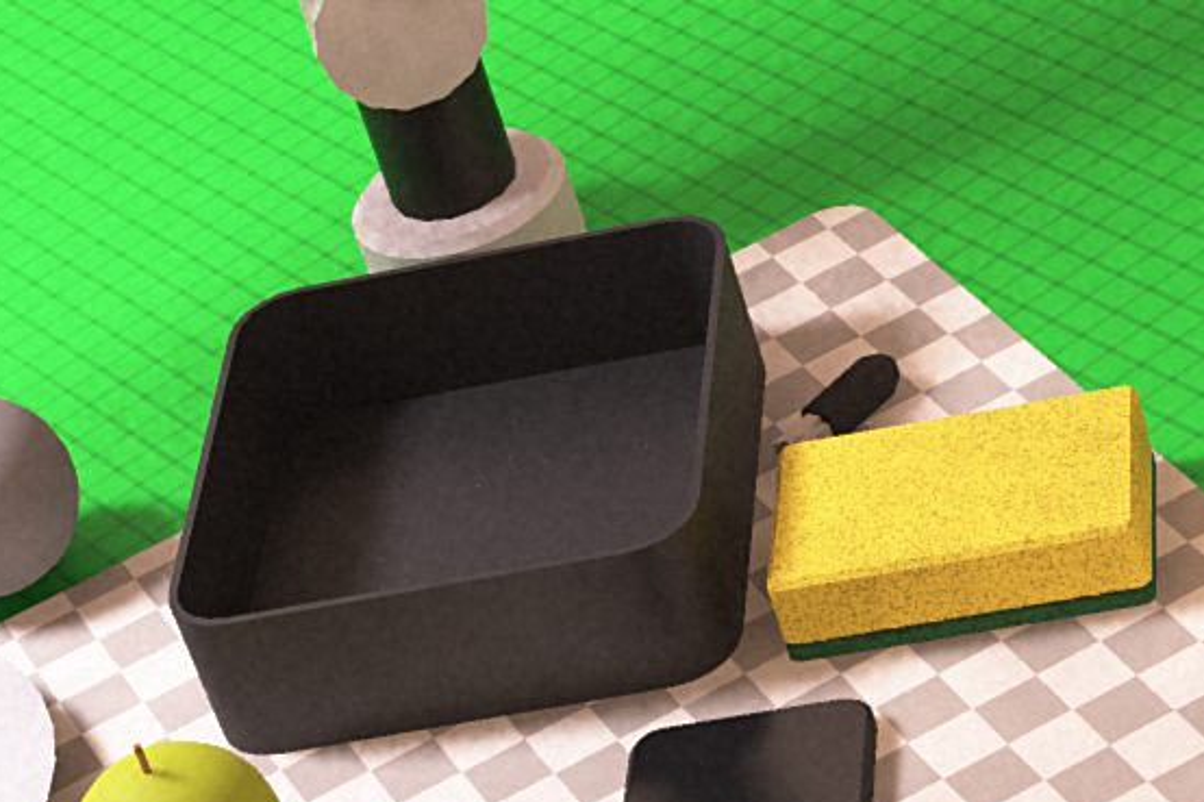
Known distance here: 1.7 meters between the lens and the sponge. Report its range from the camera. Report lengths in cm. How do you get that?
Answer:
Depth ≈ 170.0 cm (as stated)
No estimate is needed, so the answer is 170.0 cm.
